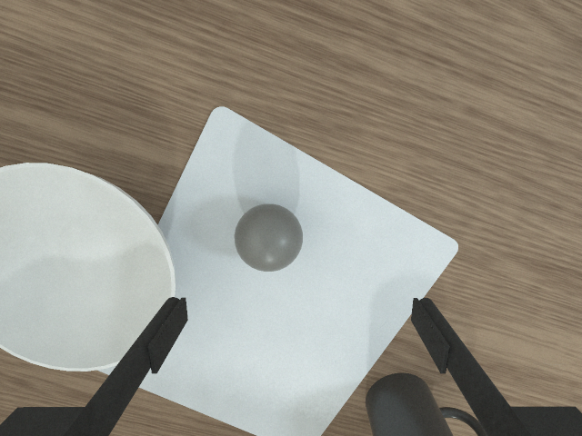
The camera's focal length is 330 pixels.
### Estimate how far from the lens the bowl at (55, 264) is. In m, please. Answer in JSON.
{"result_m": 0.309}

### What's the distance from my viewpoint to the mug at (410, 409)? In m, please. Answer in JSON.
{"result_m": 0.303}

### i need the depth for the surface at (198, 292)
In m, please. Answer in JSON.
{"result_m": 0.321}

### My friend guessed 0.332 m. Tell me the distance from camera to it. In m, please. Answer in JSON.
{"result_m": 0.321}

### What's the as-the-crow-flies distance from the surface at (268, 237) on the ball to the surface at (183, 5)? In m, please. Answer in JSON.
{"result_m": 0.19}

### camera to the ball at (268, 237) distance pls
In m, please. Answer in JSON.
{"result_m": 0.246}

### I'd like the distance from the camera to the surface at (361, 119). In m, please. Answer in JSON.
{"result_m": 0.276}

